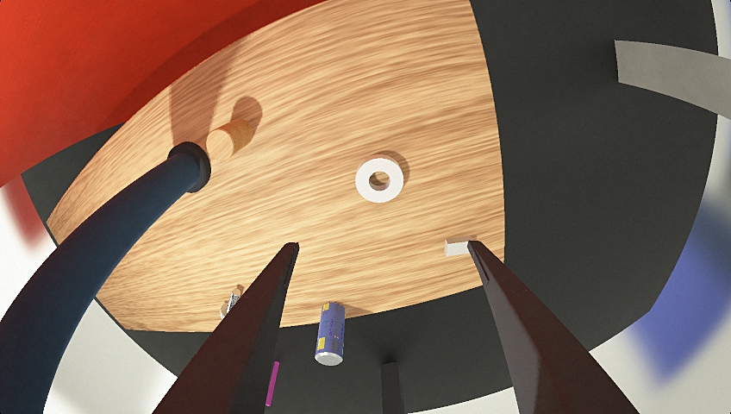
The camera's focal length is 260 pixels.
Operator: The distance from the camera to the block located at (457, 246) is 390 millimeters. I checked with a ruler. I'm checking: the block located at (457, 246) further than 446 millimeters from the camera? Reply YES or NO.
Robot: NO
